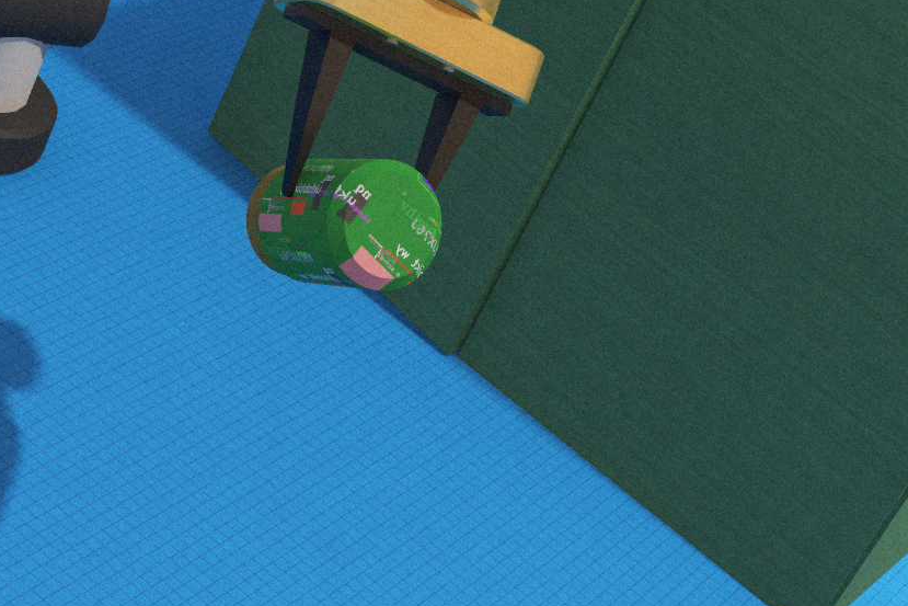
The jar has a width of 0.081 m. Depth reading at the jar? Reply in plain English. 1.591 m.
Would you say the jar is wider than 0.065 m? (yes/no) Yes.
